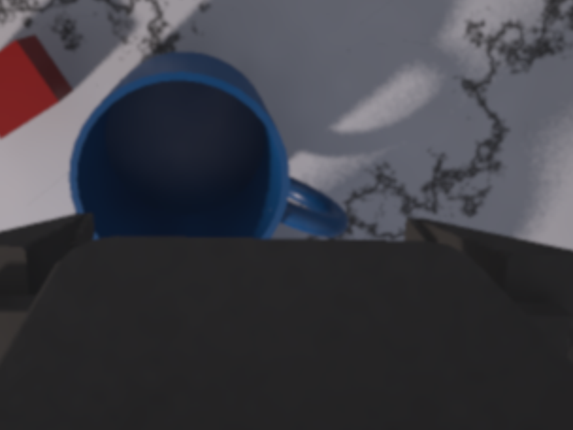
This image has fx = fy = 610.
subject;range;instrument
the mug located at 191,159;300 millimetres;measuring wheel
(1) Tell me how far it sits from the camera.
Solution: In camera coordinates, the mug located at 191,159 has a depth of 300 millimetres.
